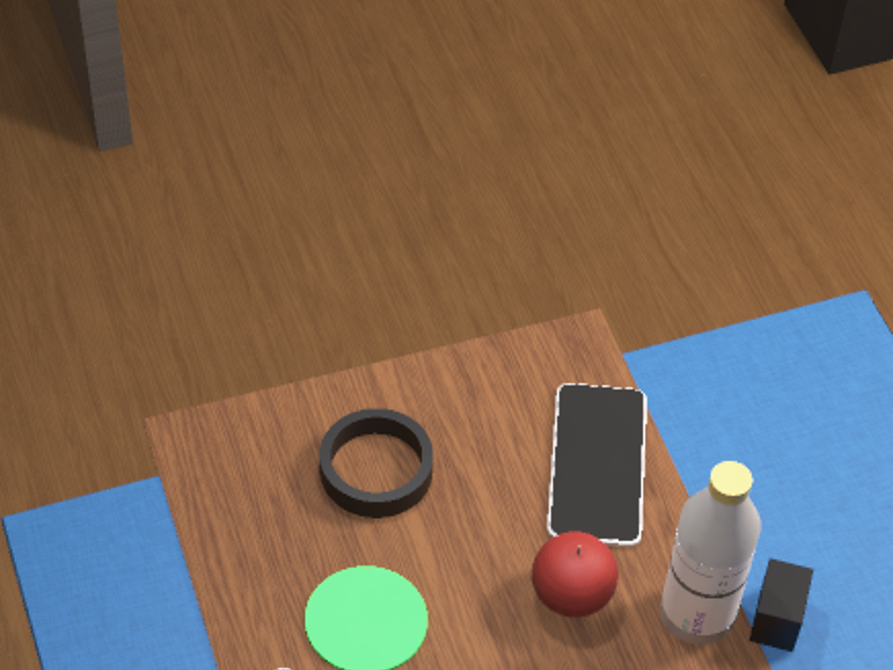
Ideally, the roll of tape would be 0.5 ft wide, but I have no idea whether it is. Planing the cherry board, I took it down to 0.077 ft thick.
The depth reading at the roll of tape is 5.9 ft.
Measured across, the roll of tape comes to 0.3 ft.
